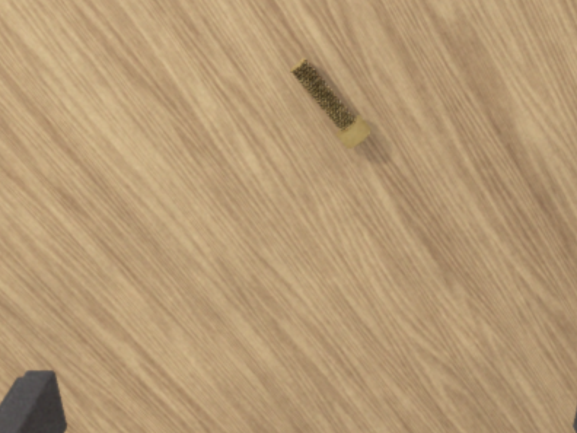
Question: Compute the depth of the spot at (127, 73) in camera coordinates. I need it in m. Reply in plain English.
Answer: It's about 0.314 metres away.

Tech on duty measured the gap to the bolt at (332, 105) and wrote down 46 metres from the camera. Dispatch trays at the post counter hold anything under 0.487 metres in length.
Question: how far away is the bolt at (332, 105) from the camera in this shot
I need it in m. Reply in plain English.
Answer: Roughly 0.303 metres. The 46 metres figure must have the wrong number or unit.

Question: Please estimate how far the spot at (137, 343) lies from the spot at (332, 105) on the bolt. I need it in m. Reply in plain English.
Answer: Straight line: 0.187 metres.

